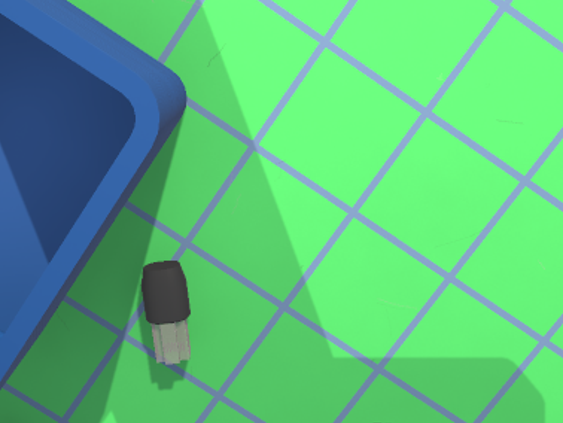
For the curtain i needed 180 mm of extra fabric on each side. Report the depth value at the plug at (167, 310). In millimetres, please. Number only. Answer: 213
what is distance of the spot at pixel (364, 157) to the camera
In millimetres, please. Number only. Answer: 219
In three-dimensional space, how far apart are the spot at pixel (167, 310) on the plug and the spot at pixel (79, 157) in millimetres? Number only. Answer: 60
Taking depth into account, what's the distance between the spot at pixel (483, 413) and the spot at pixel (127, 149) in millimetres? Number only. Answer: 176
